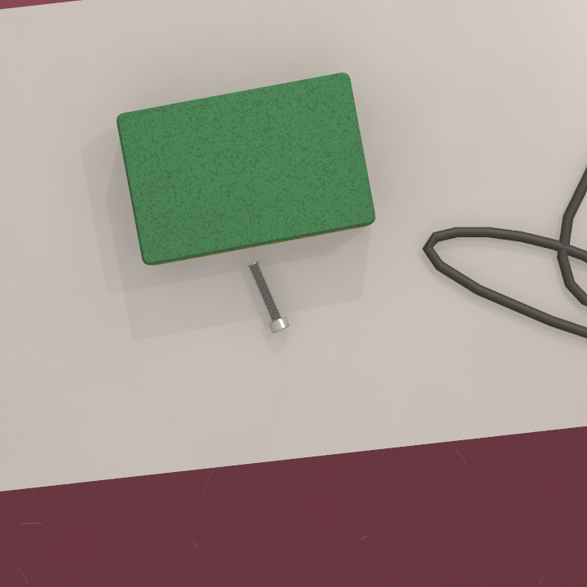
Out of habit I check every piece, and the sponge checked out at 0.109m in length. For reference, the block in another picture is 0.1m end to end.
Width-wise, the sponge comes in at 0.071m.
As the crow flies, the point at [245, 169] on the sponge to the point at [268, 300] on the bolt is 0.066m.
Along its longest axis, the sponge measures 0.109m.
